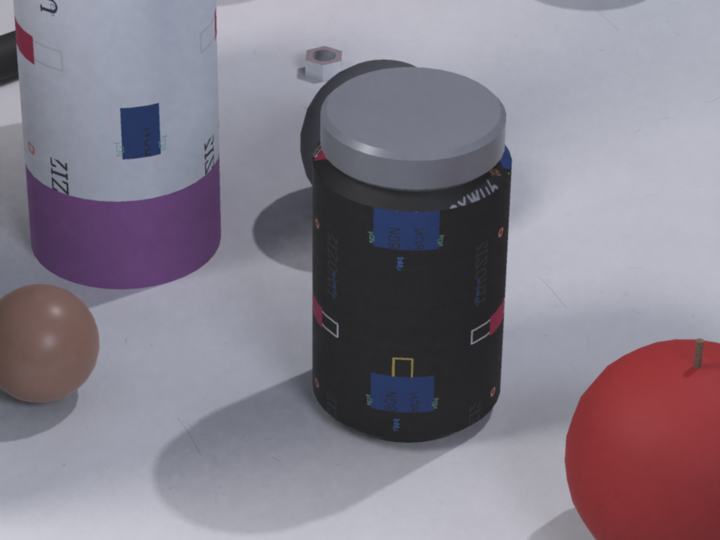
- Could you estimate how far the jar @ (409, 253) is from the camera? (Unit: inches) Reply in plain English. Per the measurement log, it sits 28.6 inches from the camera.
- Relative to the camera, the jar @ (409, 253) sits at a depth of 28.6 inches.
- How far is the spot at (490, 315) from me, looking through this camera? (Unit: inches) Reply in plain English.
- Along the camera's viewing axis, the spot at (490, 315) is 29.7 inches out.
